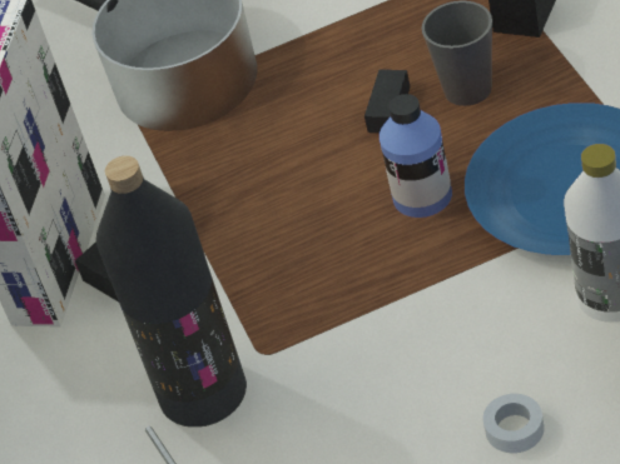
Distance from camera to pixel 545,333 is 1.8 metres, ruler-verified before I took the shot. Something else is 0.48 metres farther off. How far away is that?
2.28 metres
